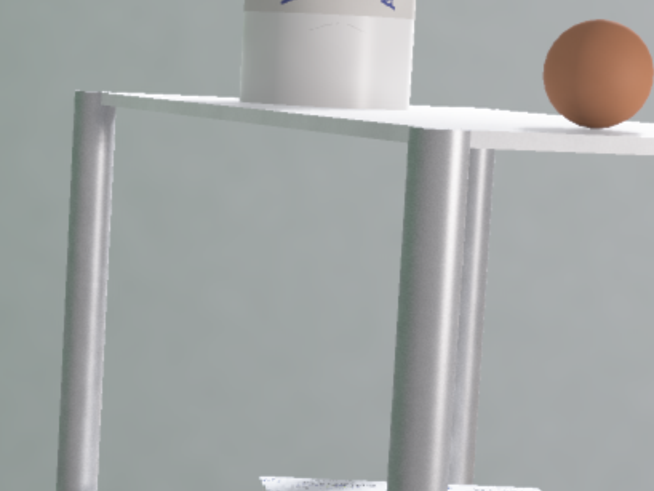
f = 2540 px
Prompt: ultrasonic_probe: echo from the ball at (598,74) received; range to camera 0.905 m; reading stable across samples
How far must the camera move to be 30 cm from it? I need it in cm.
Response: 60.5 cm

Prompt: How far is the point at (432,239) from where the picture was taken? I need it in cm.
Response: 80.4 cm

